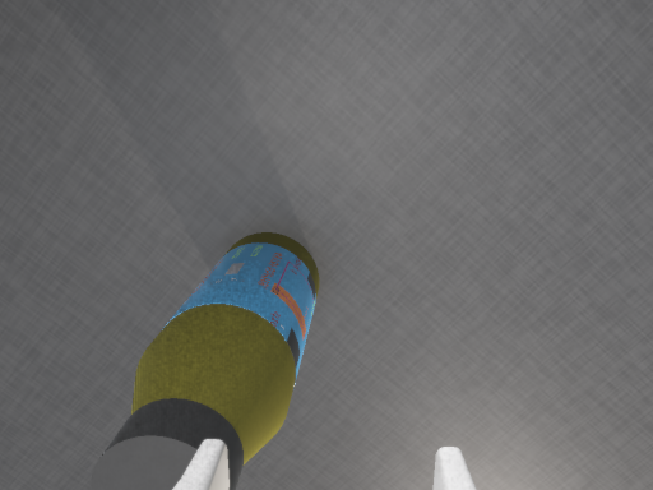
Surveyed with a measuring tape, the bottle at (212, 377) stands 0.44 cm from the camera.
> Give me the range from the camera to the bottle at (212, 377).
It looks closer to 13.1 cm, so I'd double-check that 0.44 cm.
